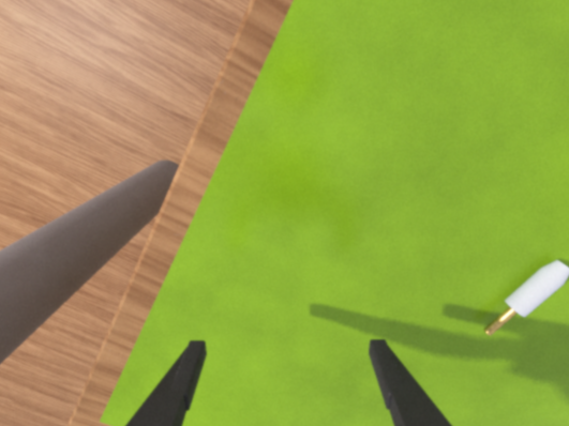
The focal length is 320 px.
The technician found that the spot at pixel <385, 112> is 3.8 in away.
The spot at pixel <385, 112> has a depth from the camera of 3.8 in.
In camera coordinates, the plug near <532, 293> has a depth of 4.4 in.
